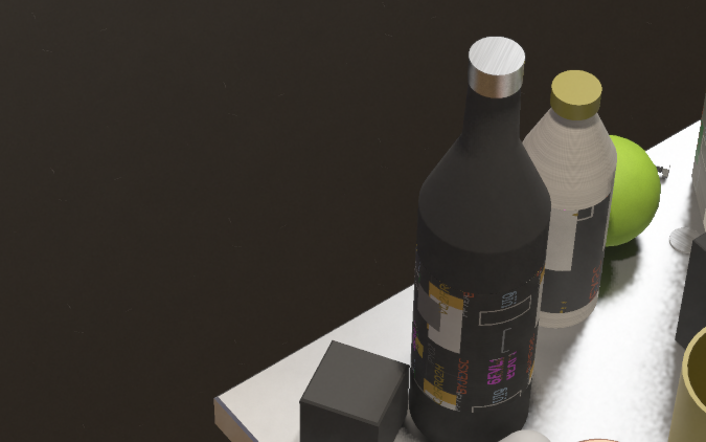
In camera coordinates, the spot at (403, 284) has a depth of 2.19m.
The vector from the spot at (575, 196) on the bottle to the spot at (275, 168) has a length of 0.57m.
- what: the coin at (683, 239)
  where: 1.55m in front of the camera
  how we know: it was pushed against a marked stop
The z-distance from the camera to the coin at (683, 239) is 1.55m.
